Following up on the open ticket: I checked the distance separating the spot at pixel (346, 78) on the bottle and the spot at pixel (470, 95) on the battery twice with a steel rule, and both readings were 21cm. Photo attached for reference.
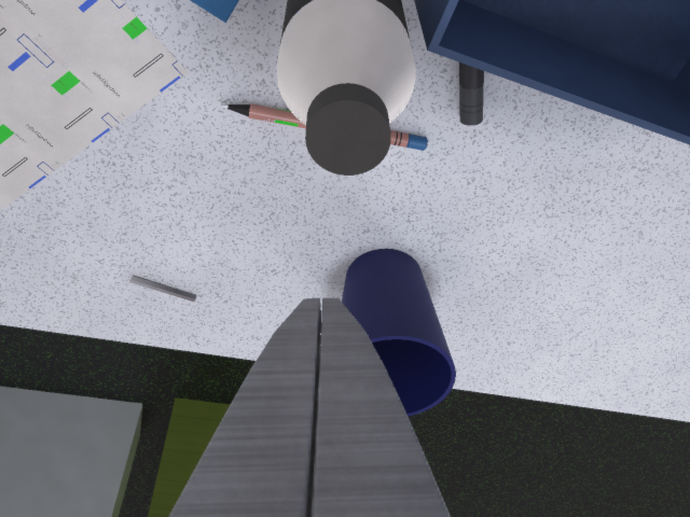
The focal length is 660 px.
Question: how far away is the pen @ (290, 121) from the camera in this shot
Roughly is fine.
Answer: roughly 50cm

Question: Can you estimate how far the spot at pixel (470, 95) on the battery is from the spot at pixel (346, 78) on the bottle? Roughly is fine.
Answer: 21cm

